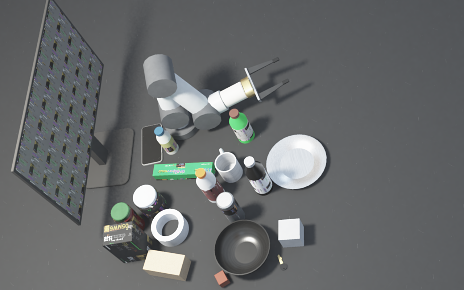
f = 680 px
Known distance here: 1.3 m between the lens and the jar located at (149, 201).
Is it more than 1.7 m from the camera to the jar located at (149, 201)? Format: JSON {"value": false}
